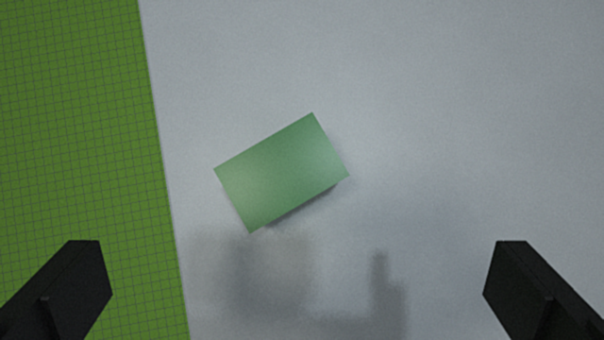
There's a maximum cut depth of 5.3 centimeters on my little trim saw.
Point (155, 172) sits 93.8 centimeters from the camera.
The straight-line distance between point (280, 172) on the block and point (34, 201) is 102.2 centimeters.
